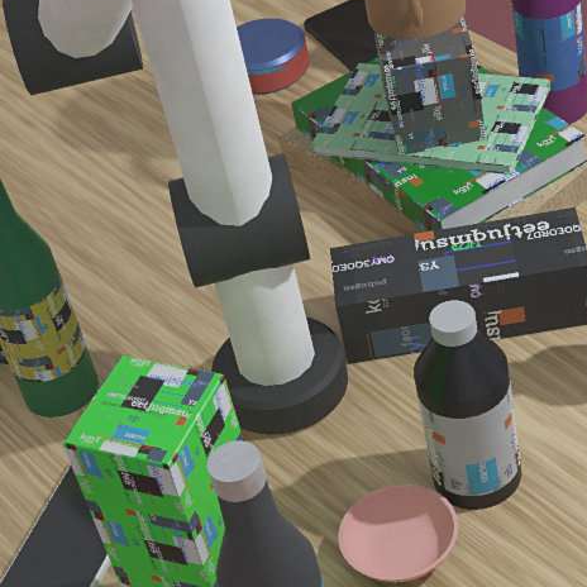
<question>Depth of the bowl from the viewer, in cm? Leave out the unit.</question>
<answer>115.1</answer>
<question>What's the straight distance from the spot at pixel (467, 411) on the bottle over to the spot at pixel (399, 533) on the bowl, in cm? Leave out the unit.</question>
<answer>11.5</answer>
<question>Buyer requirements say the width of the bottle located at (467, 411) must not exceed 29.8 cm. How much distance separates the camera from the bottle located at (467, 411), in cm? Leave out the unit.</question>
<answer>109.6</answer>
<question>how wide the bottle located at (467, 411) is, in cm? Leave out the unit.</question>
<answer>6.2</answer>
